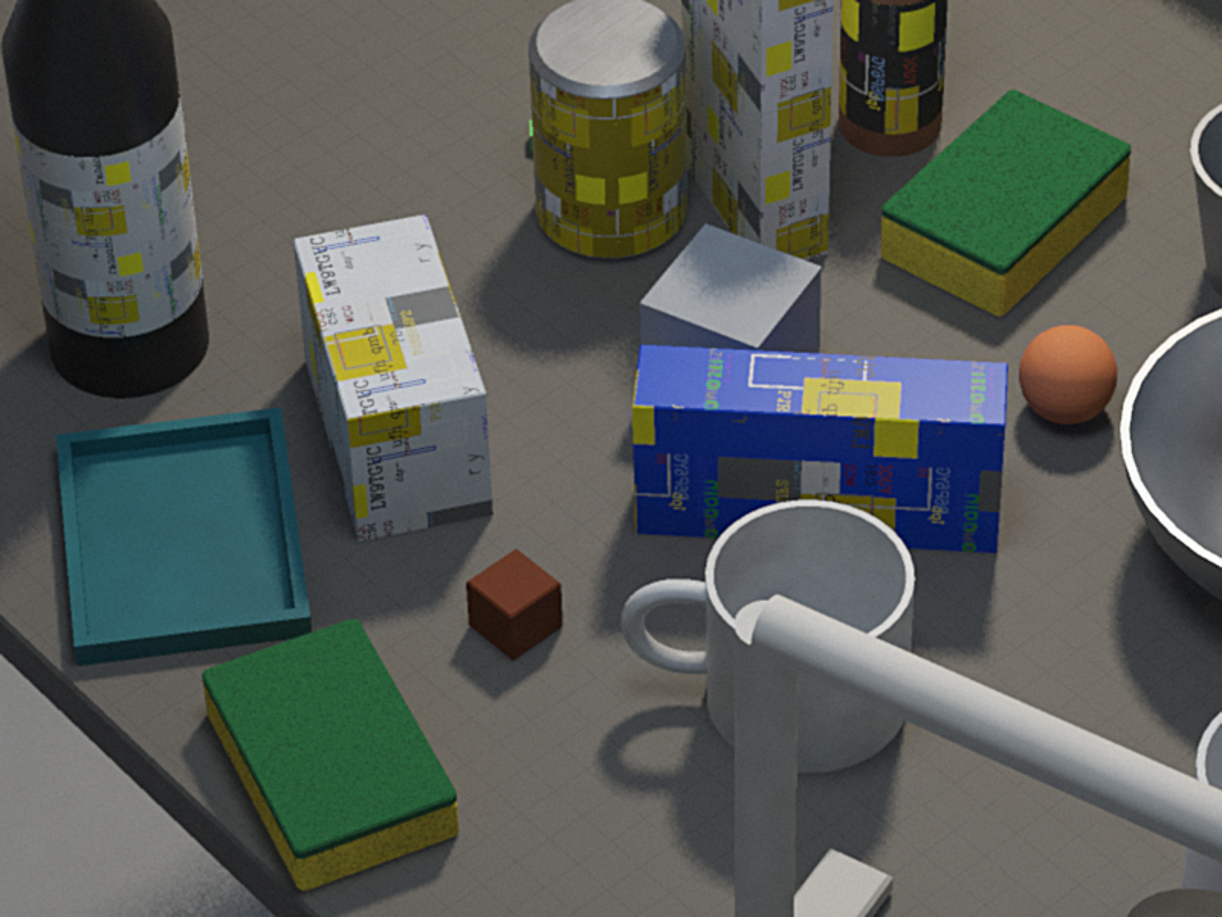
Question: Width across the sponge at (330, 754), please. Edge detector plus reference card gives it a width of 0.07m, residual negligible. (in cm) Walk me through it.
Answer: Real size = 7.0 cm (from the question)
There's nothing to calculate: the width is 7.0 cm.
